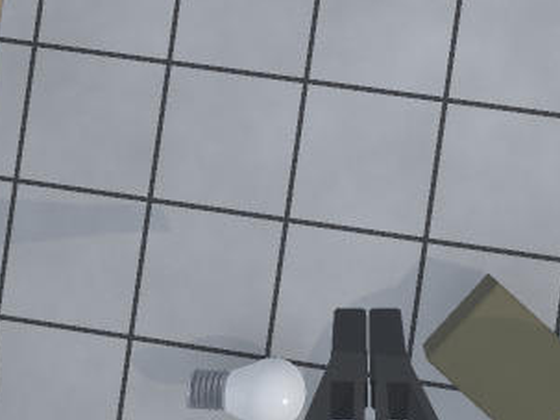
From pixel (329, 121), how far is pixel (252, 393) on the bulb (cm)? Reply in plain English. Around 10.2 centimeters.
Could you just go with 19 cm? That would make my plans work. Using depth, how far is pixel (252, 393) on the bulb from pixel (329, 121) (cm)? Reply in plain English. About 10.2 centimeters.
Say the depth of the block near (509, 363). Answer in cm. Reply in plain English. The depth is 17.5 centimeters.
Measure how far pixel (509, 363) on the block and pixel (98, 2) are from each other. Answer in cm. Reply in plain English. approx 20.6 centimeters
